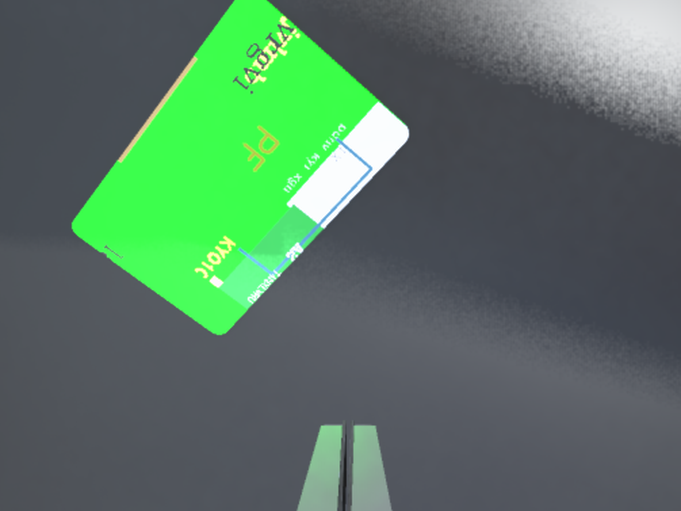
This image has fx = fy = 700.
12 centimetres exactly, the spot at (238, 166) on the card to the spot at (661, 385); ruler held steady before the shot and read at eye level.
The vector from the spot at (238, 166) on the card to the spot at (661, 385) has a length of 12 centimetres.
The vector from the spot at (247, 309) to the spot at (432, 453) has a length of 7 centimetres.
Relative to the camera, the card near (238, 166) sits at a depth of 16 centimetres.
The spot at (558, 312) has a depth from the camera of 17 centimetres.
